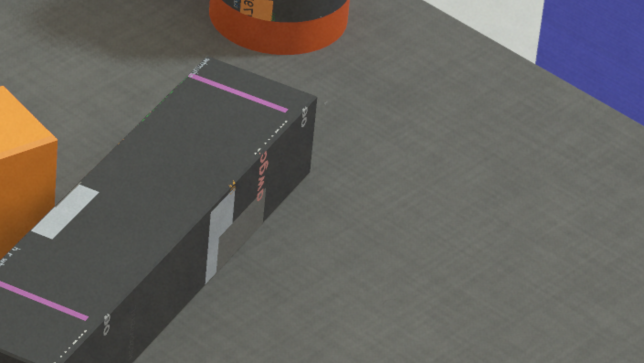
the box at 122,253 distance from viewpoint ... 125 cm.
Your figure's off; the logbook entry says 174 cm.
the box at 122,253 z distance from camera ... 174 cm.
